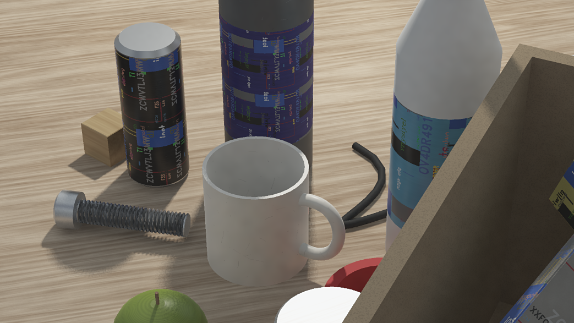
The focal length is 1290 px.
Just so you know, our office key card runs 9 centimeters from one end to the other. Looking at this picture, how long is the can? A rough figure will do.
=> about 14 centimeters
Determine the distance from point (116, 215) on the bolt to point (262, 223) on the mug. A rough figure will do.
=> about 14 centimeters
